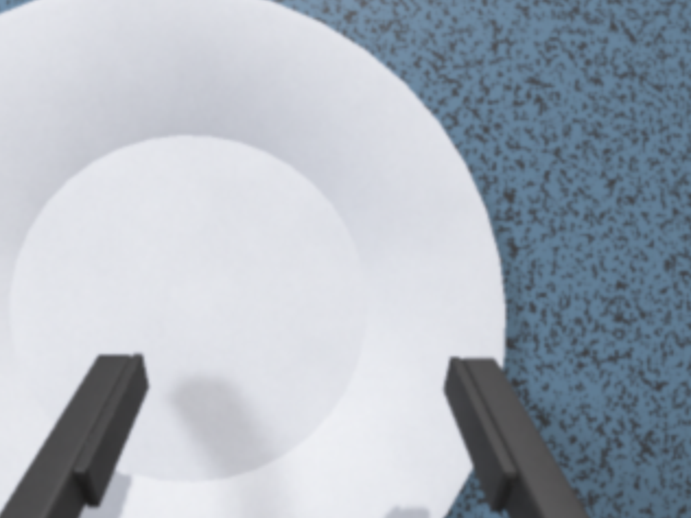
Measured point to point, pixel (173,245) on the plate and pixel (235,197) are 0.02 m apart.
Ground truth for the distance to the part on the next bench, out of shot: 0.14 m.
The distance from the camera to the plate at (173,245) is 0.11 m.
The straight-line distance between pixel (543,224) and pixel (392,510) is 0.1 m.
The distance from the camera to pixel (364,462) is 0.11 m.
